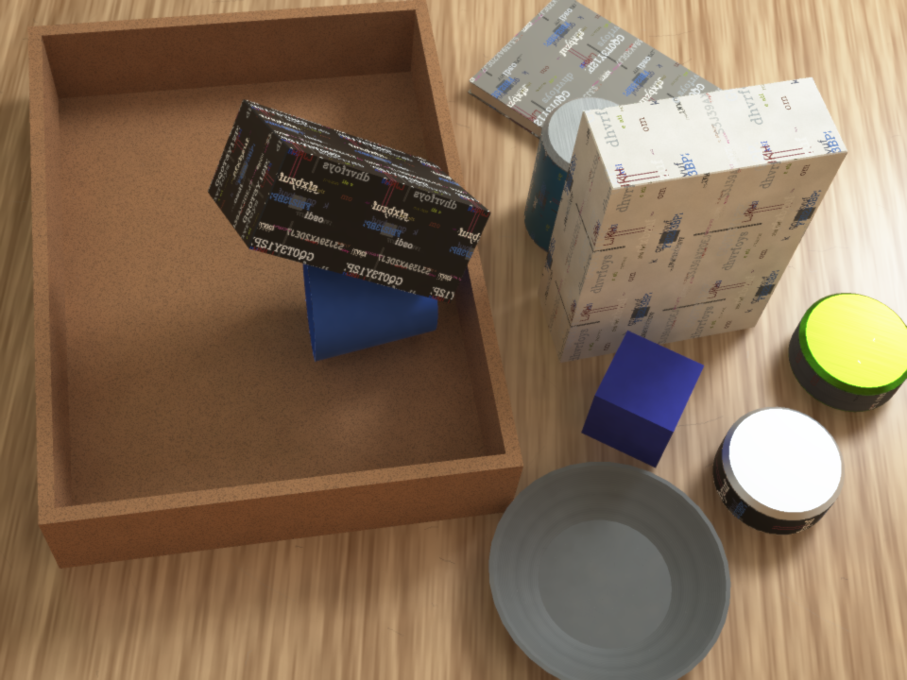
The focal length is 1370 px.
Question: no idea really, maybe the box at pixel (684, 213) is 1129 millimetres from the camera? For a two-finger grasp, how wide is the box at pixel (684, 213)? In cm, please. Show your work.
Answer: Distance ≈ 91.5 cm
Endpoints: (550, 240), (822, 199)
Size in the image = √((822 − 550)² + (240 − 199)²) = 275 px
Real size = distance × size in the image / focal length = 91.5 × 275 / 1370 = 18.4 cm
